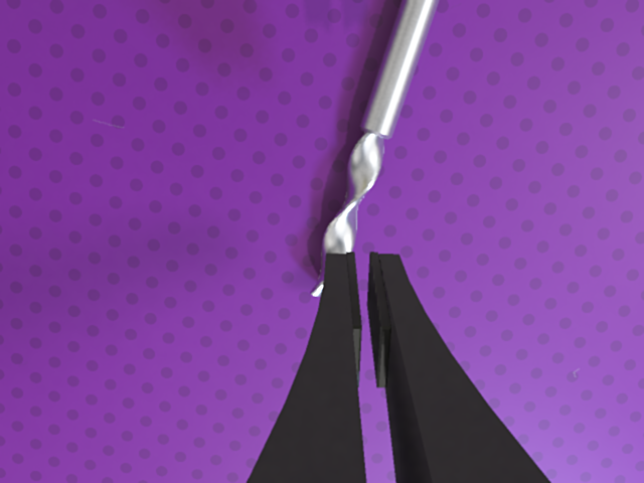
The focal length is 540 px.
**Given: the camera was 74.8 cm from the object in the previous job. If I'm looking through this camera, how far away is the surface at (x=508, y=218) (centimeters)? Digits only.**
18.9

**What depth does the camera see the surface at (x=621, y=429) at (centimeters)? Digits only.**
20.7

